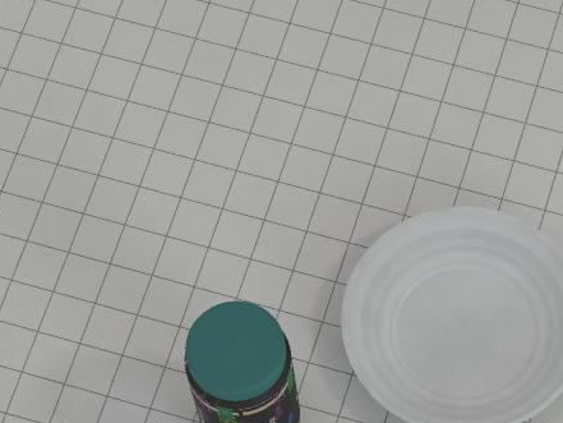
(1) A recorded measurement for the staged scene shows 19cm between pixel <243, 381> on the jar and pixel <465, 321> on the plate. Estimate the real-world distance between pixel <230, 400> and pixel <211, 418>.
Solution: 4cm
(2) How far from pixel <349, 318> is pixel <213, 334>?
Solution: 13.1cm
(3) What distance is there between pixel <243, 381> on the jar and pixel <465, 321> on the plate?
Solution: It's 19cm.
